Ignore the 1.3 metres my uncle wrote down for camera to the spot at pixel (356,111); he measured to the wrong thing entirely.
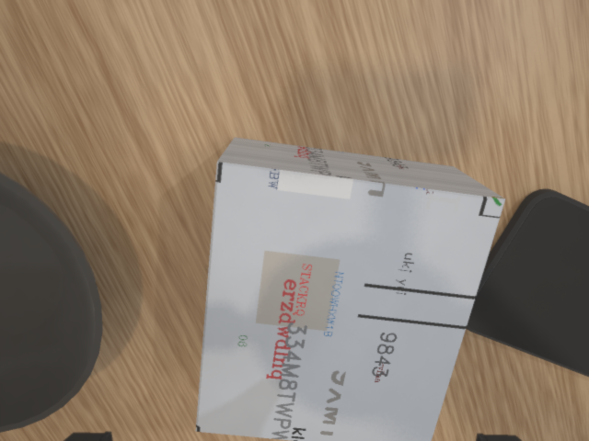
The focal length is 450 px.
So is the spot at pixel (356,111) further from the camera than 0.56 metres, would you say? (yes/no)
No
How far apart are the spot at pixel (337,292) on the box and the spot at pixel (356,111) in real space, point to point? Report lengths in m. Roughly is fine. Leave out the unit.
0.08
